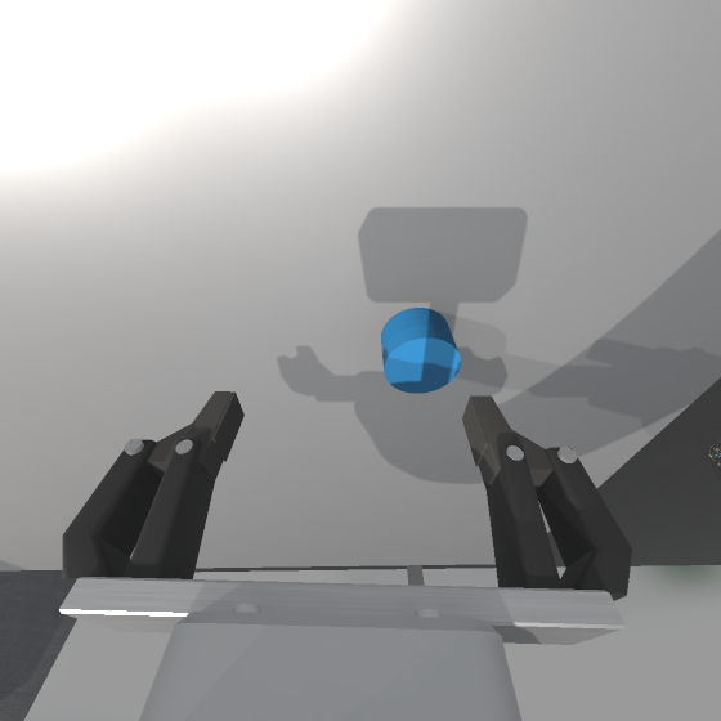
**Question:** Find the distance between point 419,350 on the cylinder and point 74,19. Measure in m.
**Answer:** 0.164

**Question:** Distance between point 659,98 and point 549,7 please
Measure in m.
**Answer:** 0.052

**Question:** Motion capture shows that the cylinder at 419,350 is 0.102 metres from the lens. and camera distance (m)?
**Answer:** 0.102

